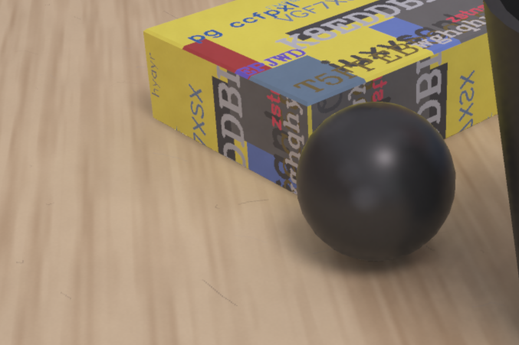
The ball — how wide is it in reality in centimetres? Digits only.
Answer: 3.7
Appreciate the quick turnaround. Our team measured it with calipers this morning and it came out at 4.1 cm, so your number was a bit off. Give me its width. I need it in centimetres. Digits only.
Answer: 4.1
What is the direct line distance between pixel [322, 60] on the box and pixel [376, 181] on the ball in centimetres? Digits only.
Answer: 7.5
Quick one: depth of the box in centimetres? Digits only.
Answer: 34.5
